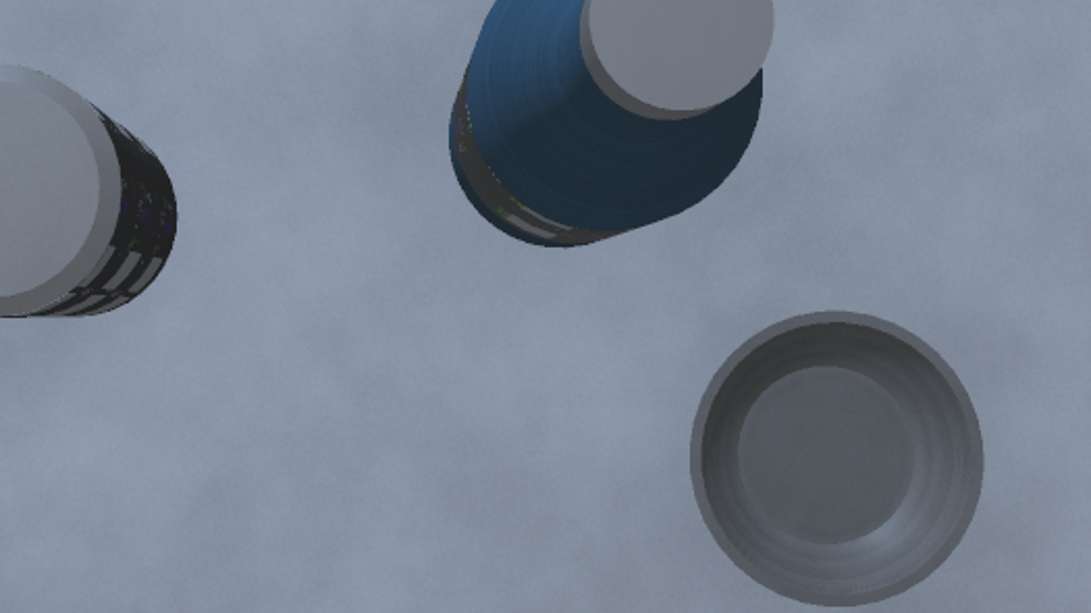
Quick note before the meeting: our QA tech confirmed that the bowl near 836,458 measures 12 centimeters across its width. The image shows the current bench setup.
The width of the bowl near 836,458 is 12 centimeters.
